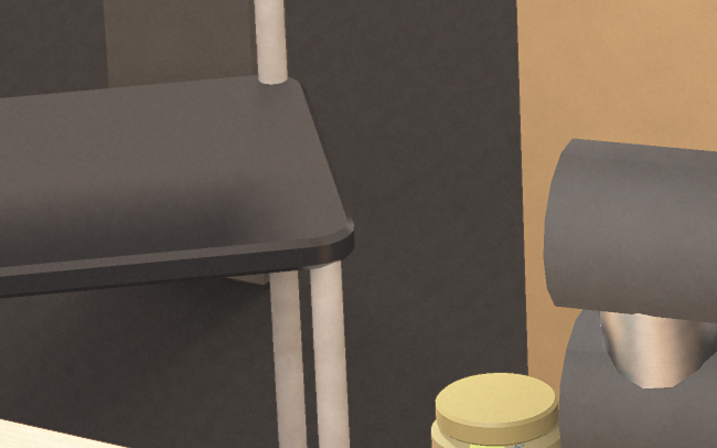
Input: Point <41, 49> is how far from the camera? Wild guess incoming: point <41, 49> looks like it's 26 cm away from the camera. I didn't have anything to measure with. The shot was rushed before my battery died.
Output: 585 cm.
